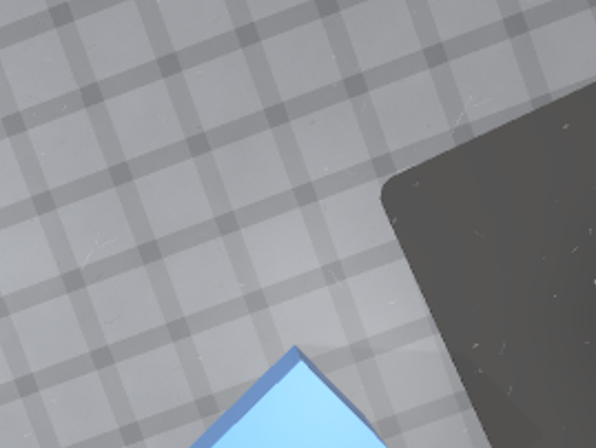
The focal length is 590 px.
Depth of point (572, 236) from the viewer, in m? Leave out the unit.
0.241

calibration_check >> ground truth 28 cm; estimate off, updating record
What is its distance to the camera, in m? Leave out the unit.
0.28

